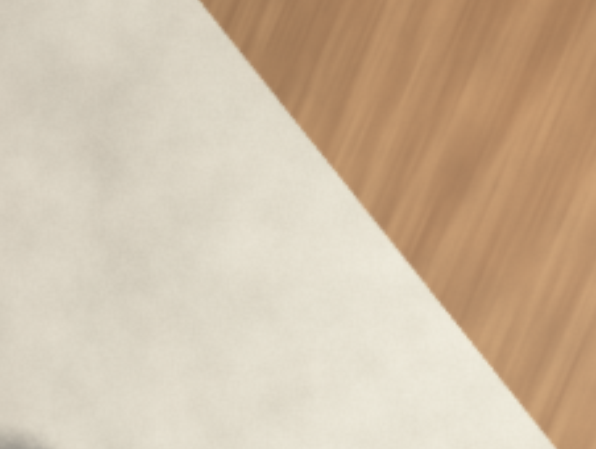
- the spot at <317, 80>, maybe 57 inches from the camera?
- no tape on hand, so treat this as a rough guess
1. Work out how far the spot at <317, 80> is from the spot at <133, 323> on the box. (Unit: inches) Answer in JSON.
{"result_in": 4}
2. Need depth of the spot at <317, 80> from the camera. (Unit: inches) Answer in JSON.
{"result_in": 11}
